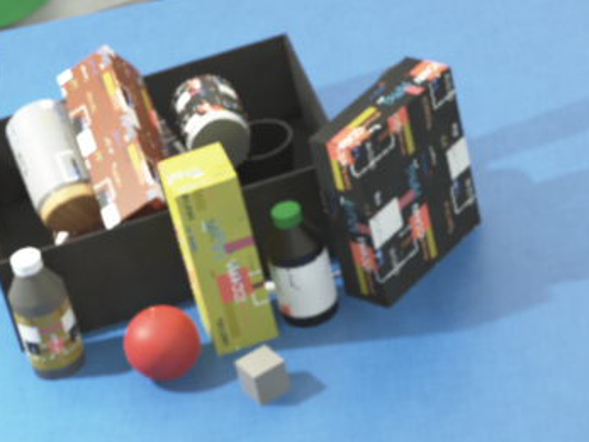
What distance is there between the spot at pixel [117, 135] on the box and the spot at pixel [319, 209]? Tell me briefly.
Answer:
I'd say 0.8 feet.
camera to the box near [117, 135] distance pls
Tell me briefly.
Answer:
It's roughly 9.1 feet from the lens.
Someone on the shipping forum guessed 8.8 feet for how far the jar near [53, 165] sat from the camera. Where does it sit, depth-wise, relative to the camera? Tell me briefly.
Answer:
It's roughly 9.1 feet from the lens.
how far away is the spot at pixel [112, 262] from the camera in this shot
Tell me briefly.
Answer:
9 feet from the camera.
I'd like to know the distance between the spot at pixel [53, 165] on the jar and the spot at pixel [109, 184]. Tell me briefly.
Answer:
About 0.2 feet.
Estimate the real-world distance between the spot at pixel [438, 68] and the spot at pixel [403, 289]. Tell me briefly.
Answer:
I get 0.8 feet.
